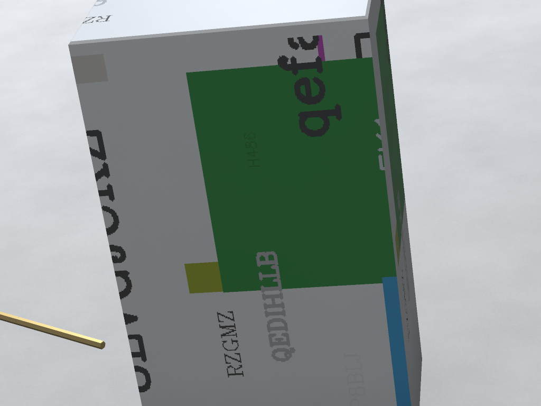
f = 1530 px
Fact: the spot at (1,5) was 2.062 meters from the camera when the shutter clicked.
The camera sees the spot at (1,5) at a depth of 2.062 meters.
